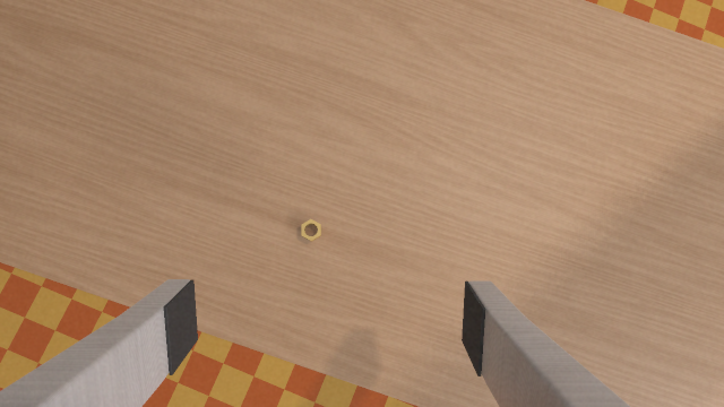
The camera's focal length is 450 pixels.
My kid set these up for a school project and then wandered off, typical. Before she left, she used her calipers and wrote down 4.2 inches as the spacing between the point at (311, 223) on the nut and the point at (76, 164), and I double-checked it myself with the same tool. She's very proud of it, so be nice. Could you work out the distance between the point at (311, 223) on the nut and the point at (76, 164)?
4.2 inches.
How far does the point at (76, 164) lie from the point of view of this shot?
About 7.8 inches.
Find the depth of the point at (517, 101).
About 8.4 inches.
